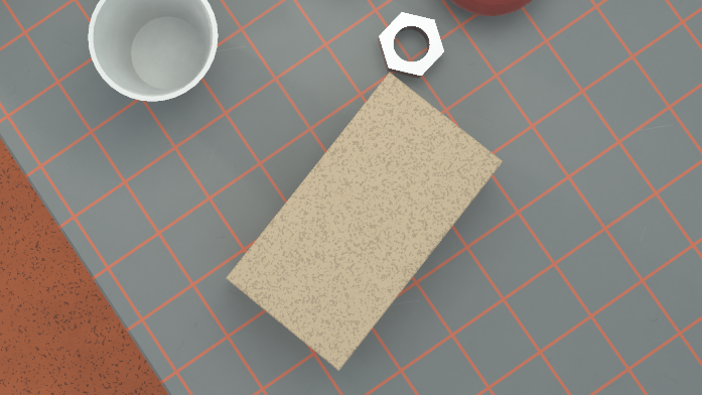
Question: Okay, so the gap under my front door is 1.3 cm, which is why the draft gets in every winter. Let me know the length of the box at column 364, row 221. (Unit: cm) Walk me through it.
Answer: Distance from the camera ≈ 89.0 cm
Opposite edges: (282, 324), (446, 116)
Span in the image = √((446 - 282)² + (324 - 116)²) = 265 px
Focal length ≈ 1450 px
Real span = distance from the camera × span in the image / focal length = 89.0 × 265 / 1450 = 16.3 cm
